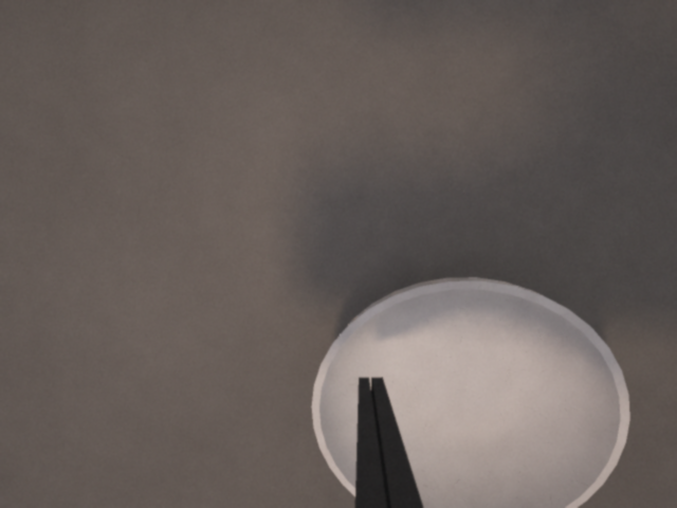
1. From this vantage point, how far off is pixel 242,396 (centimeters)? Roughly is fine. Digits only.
19
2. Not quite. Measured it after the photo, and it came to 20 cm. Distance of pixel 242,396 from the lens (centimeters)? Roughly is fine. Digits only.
20
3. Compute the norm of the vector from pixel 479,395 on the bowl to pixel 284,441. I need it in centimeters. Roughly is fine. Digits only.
11
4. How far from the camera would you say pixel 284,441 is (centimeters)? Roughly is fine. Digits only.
20
